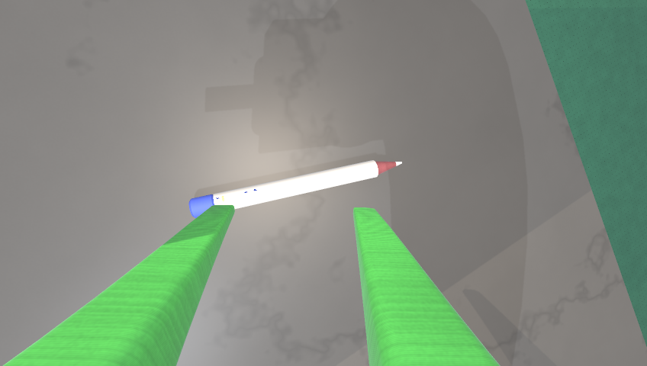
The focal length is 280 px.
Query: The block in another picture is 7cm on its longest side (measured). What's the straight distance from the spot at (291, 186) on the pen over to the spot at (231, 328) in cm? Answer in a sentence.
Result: In the real scene, the spot at (291, 186) on the pen and the spot at (231, 328) are separated by 9cm, point to point.
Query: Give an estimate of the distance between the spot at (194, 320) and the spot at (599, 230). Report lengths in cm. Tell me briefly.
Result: Straight-line distance, the spot at (194, 320) to the spot at (599, 230): 30cm.
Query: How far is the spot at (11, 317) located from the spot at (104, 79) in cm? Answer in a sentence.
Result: Measured point to point, the spot at (11, 317) and the spot at (104, 79) are 13cm apart.
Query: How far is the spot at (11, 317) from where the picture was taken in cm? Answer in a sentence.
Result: The distance between the lens and the spot at (11, 317) is 14cm.
